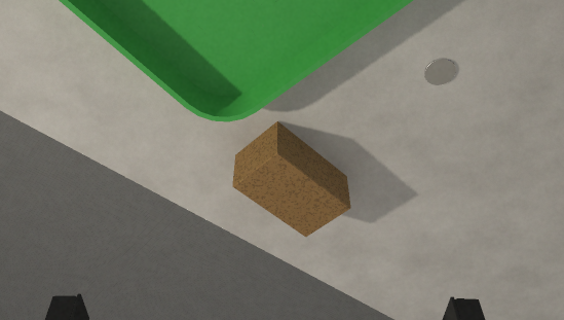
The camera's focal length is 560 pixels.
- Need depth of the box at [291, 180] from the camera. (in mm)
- 486 mm
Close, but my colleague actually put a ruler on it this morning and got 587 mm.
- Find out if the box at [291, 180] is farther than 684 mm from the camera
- Nope
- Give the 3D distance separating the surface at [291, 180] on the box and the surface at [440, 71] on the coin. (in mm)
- 185 mm
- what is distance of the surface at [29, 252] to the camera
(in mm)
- 2065 mm
